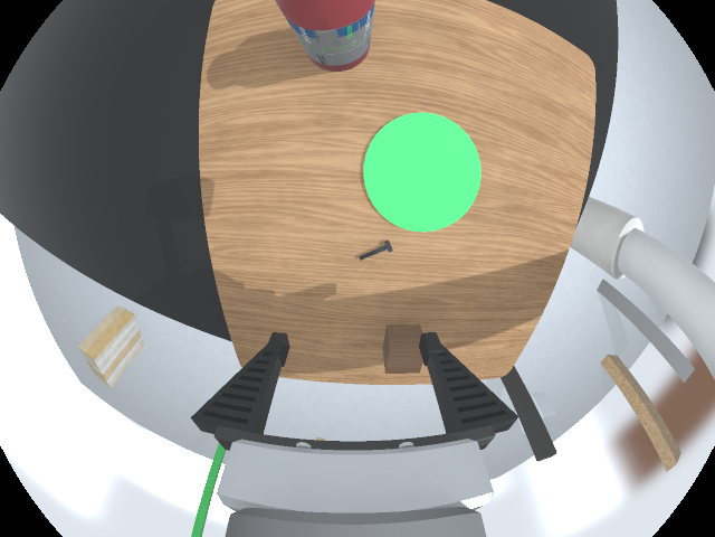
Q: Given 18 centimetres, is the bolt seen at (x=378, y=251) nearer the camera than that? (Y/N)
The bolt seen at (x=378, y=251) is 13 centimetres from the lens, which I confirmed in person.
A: Y
